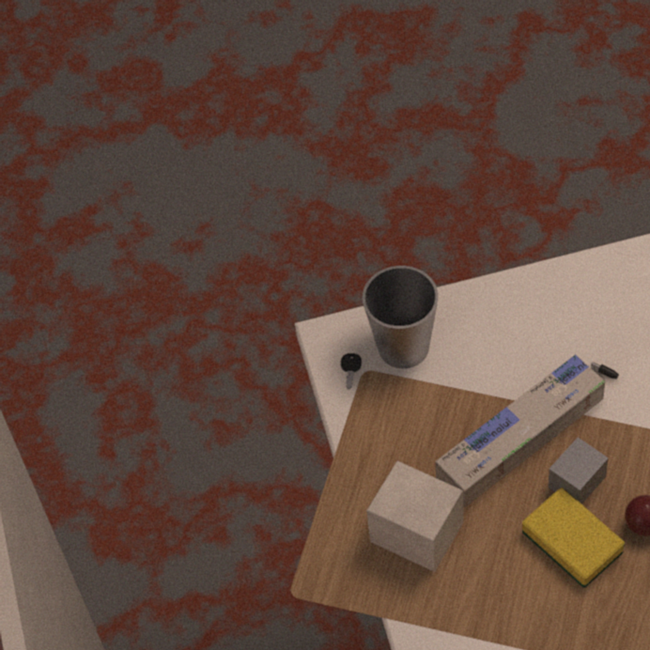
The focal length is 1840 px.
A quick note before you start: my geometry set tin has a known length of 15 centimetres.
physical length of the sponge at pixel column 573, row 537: 9 centimetres.
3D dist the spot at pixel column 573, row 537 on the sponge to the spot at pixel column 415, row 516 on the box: 17 centimetres.
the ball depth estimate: 188 centimetres.
